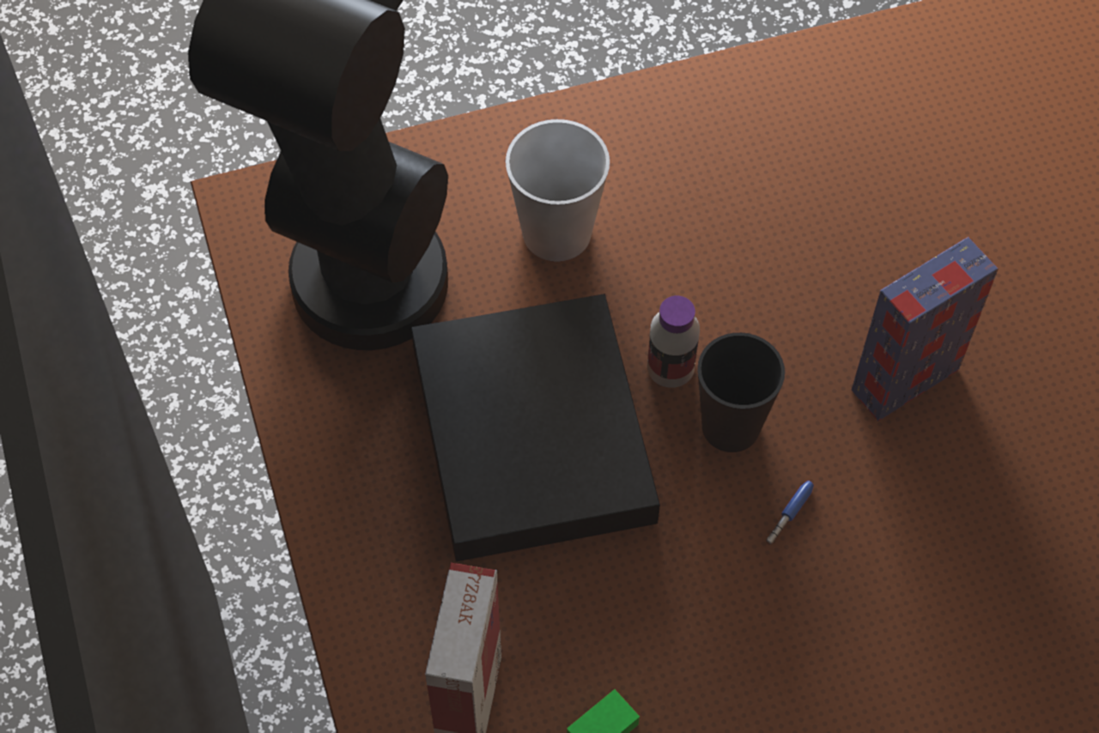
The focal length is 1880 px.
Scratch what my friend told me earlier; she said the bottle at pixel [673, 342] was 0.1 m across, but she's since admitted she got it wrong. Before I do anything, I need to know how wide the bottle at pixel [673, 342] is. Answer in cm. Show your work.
Depth: about 161.8 cm
Opposite edges: (649, 338), (697, 344)
Apparent size = sqrt((697 - 649)^2 + (344 - 338)^2) = 48 px
Real size = depth * apparent size / focal length = 161.8 * 48 / 1880 = 4.1 cm
